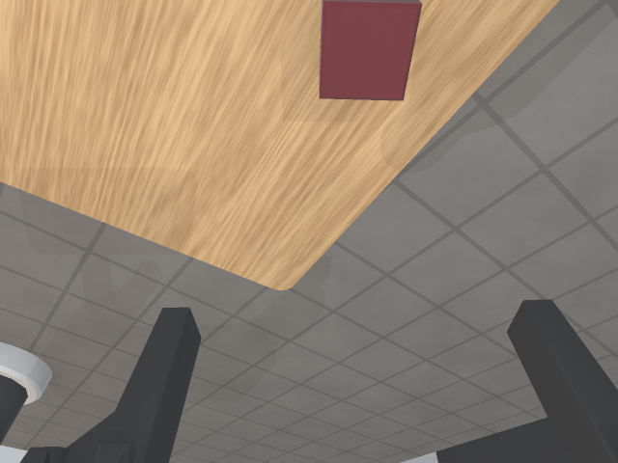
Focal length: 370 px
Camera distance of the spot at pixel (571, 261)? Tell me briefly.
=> The depth is 24 centimetres.
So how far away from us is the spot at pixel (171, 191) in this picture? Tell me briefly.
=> 20.6 centimetres, roughly.
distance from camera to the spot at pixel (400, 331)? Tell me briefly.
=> Approximately 29.7 centimetres.
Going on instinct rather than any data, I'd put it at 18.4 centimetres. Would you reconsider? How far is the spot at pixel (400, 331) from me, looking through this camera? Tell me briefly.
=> It's about 29.7 centimetres away.
